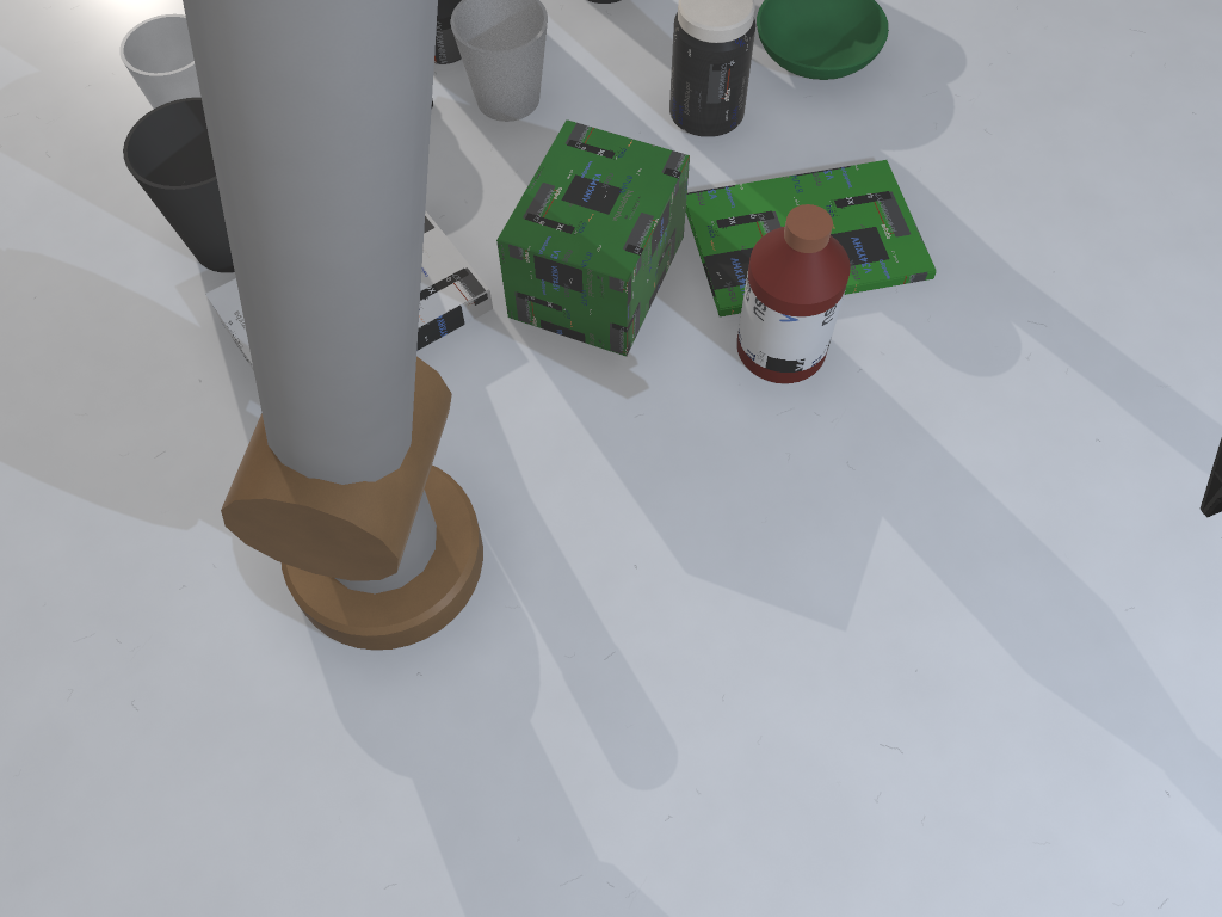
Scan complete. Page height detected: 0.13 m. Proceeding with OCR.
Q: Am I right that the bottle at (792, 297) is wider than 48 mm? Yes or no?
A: yes
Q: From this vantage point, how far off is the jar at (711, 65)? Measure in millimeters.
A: 868 mm
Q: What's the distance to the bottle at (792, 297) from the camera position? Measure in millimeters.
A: 736 mm
